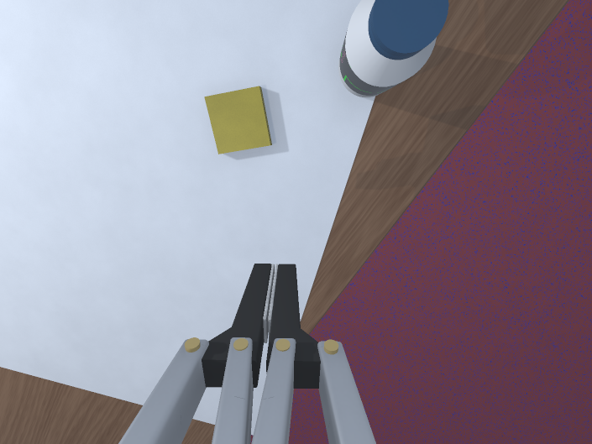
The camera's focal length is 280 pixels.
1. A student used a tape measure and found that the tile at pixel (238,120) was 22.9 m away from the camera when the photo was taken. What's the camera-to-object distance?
22.9 m can't be right. It looks like about 22.9cm.
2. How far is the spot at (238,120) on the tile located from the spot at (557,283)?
157cm.
